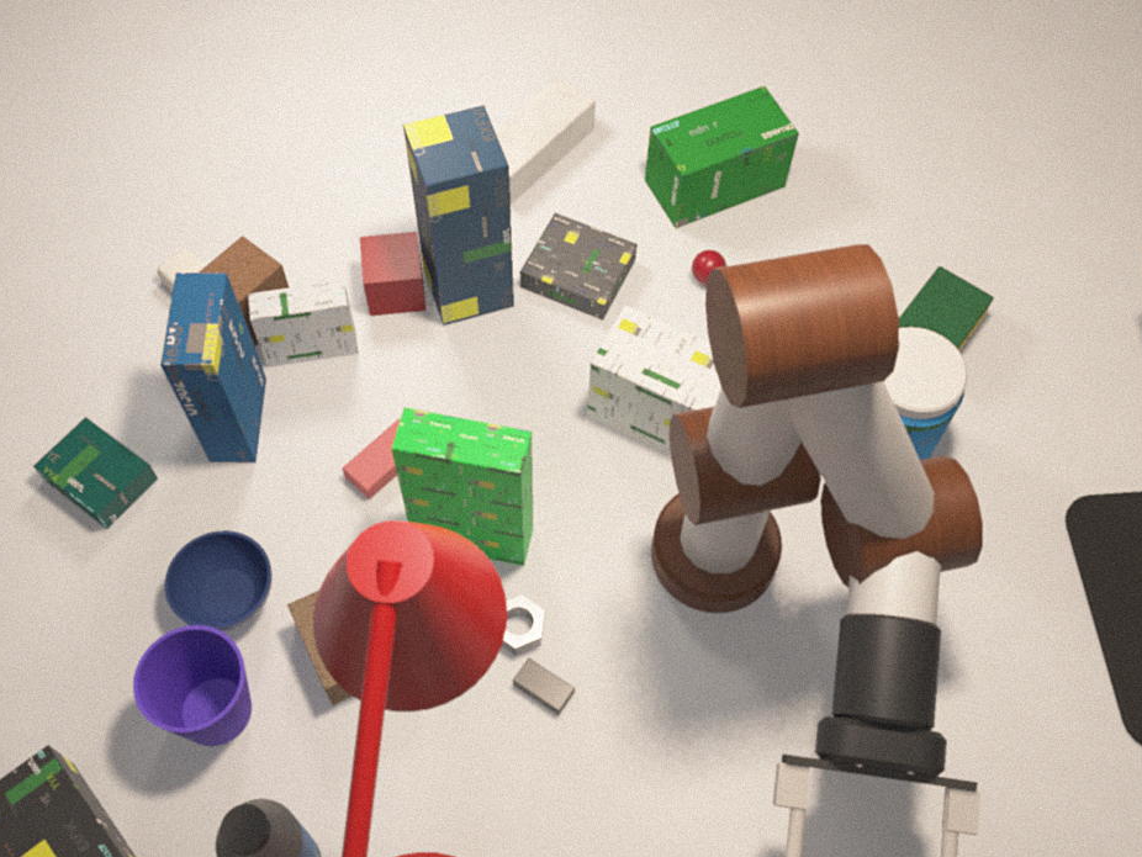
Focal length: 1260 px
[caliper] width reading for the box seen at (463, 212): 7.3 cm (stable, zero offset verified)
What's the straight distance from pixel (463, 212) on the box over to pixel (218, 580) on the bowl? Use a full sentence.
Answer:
The vector from pixel (463, 212) on the box to pixel (218, 580) on the bowl has a length of 34.1 cm.
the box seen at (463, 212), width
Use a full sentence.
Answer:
Width-wise, the box seen at (463, 212) comes in at 7.3 cm.
